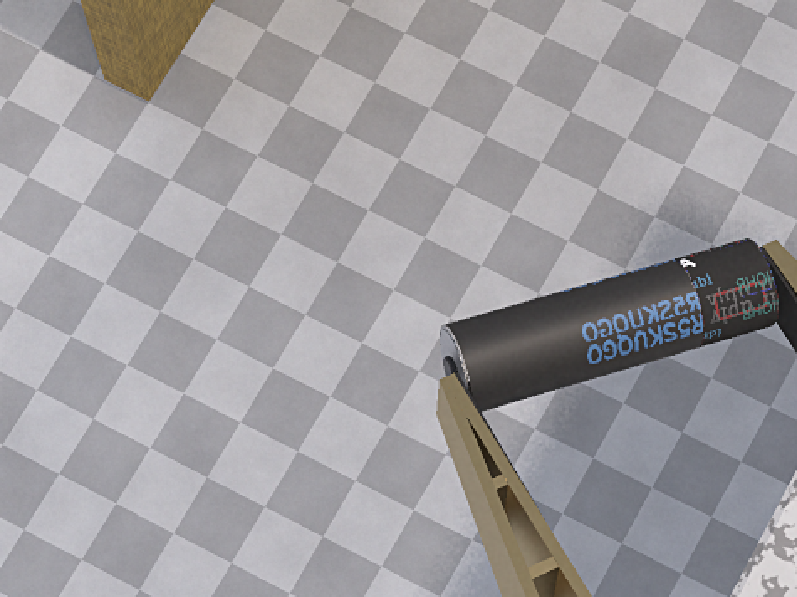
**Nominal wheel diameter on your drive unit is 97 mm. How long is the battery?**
67 mm

